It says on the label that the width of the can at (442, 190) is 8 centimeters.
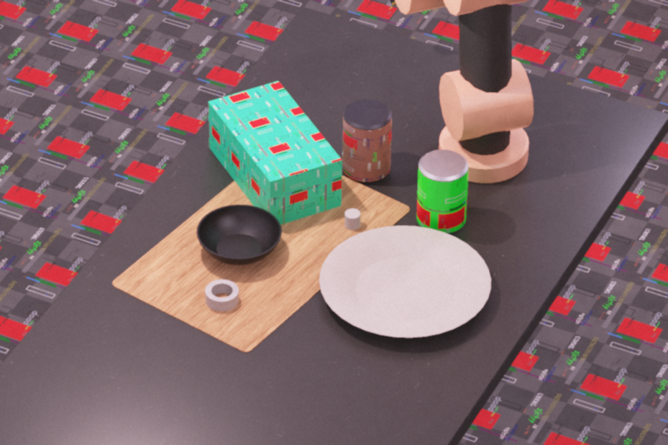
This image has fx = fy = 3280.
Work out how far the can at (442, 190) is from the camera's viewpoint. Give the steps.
Physical size = 8.0 cm (given)
Opposite edges: (418, 190), (466, 192)
Size in pixels = sqrt((466 - 418)^2 + (192 - 190)^2) = 48 px
Depth = focal length * physical size / size in pixels = 3280 * 8.0 / 48 = 546.7 cm
